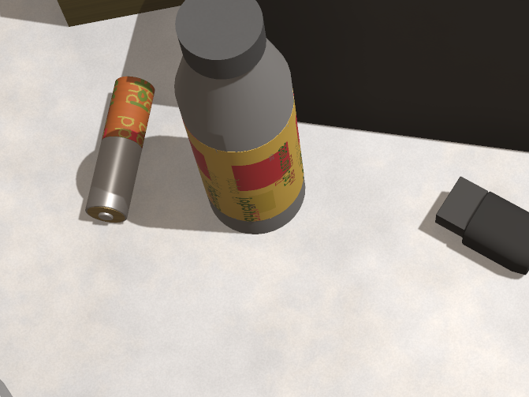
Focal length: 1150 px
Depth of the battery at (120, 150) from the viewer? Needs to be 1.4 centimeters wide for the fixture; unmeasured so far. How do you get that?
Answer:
Real size ≈ 1.8 cm
Opposite edges: (100, 144), (140, 153)
Size in the image = √((140 - 100)² + (153 - 144)²) = 41 px
Depth = focal length · real size / size in the image = 1150 · 1.8 / 41 = 50.5 cm
